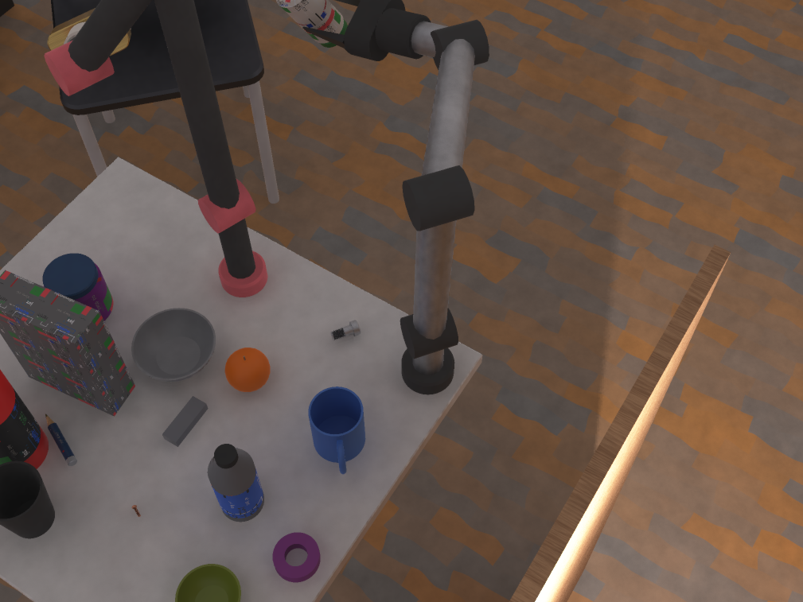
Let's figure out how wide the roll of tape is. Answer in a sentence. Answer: Measured across, the roll of tape comes to 0.06m.
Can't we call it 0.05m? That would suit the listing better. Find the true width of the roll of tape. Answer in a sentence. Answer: For the roll of tape, the width is 0.06m.
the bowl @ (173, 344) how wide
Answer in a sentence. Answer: The physical width of the bowl @ (173, 344) comes out to 0.13m.
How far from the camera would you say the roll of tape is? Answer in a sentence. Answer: The depth of the roll of tape is 1.42m.
